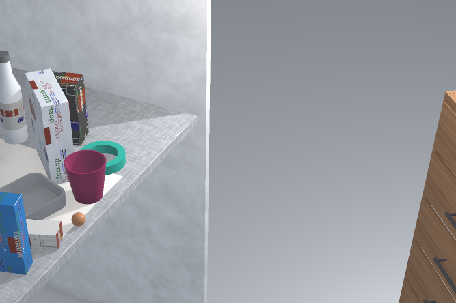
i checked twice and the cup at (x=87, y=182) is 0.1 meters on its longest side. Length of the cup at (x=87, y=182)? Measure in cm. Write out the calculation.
Real span = 10.0 cm (your figure)
So the length is 10.0 cm.
